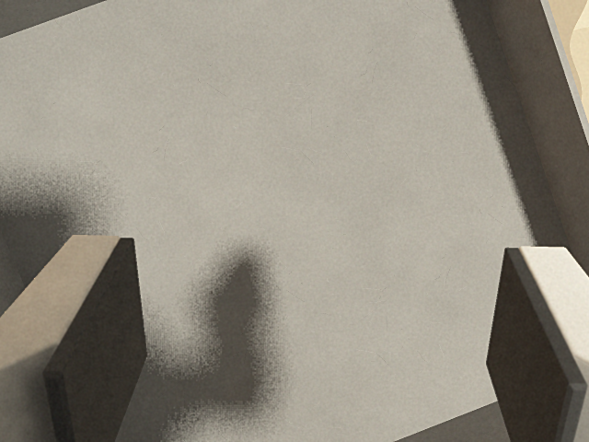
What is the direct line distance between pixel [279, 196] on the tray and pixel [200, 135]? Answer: Around 33 millimetres.
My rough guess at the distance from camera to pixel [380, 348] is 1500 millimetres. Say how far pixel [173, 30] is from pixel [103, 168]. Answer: Around 51 millimetres.
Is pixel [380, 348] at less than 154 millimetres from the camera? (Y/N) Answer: N.
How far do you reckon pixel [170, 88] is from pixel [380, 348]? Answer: Around 114 millimetres.
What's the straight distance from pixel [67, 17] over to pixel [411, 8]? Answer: Around 114 millimetres.
